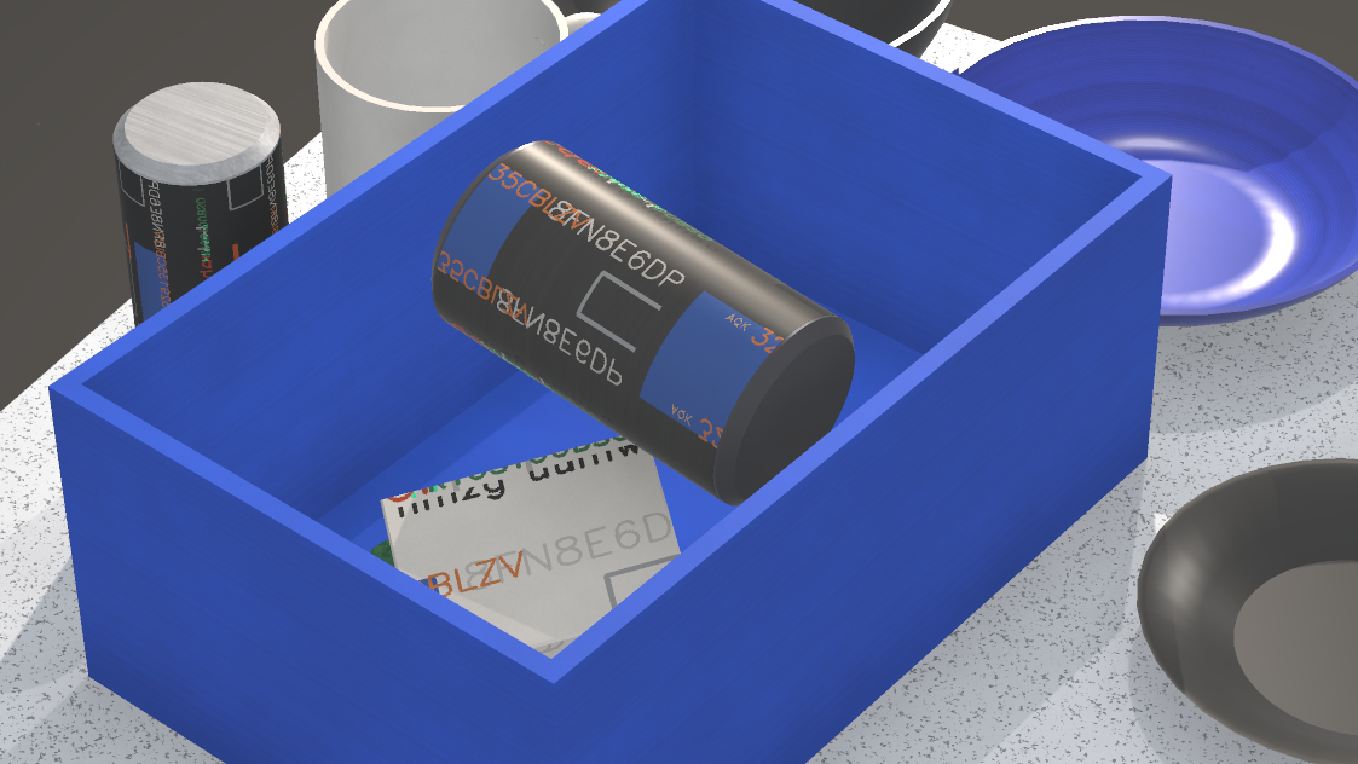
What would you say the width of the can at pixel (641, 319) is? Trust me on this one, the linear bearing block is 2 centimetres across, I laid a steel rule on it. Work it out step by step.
Distance from the camera ≈ 119.8 cm
Endpoints: (582, 410), (699, 231)
Size in pixels = sqrt((699 - 582)^2 + (410 - 231)^2) = 214 px
Focal length ≈ 3940 px
Real size = distance from the camera * size in pixels / focal length = 119.8 * 214 / 3940 = 6.5 cm
